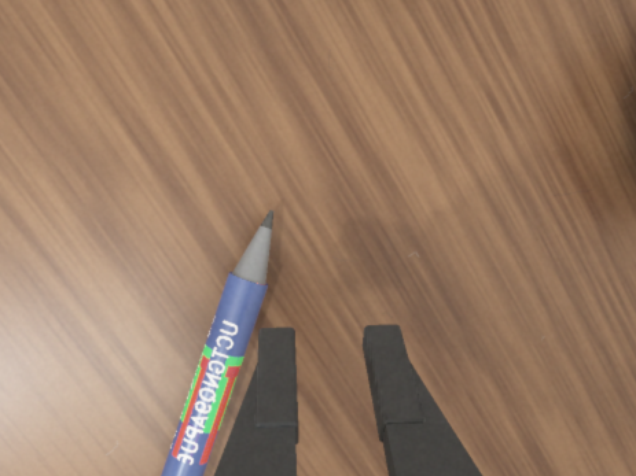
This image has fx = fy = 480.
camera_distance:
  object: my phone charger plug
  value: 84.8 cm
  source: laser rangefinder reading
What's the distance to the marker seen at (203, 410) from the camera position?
15.6 cm
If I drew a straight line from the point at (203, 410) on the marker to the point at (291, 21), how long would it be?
13.5 cm
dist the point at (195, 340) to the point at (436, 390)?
9.6 cm
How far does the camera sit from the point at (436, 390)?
19.1 cm
